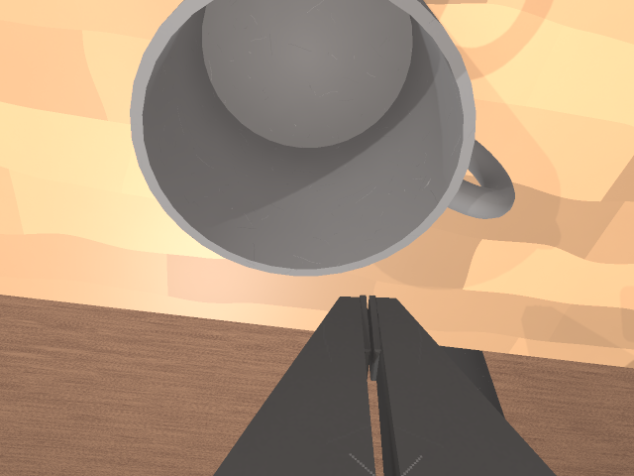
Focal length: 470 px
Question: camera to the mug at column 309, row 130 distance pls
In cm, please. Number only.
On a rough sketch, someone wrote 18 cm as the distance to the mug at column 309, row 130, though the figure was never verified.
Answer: 20.4

